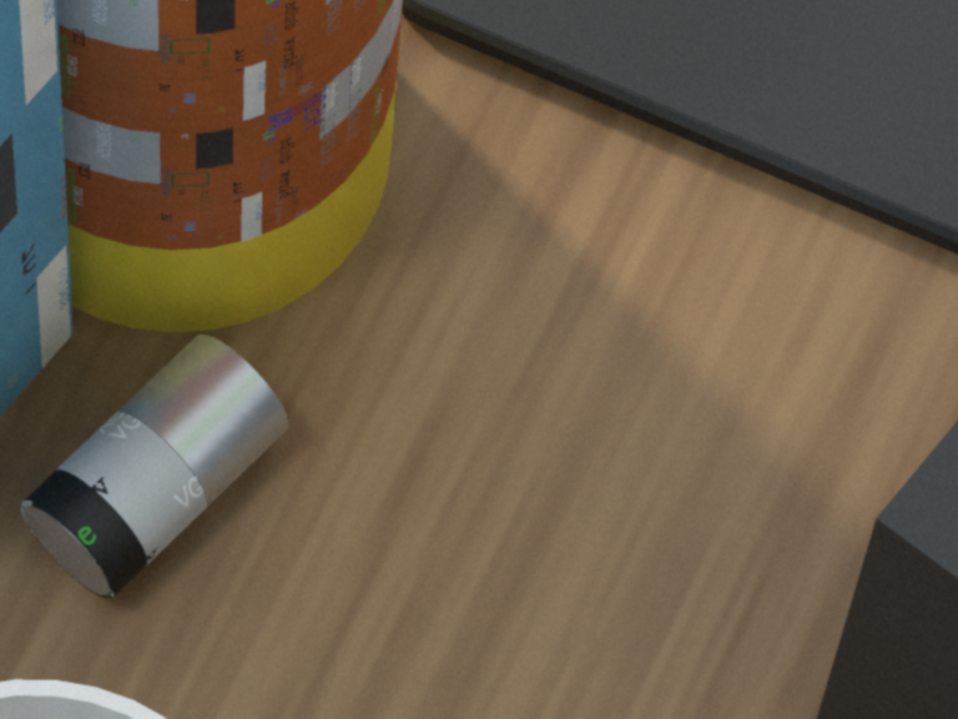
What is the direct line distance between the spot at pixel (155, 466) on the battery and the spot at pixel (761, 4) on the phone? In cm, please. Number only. 16.8
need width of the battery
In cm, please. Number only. 2.5
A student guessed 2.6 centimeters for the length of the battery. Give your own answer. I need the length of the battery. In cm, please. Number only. 5.4
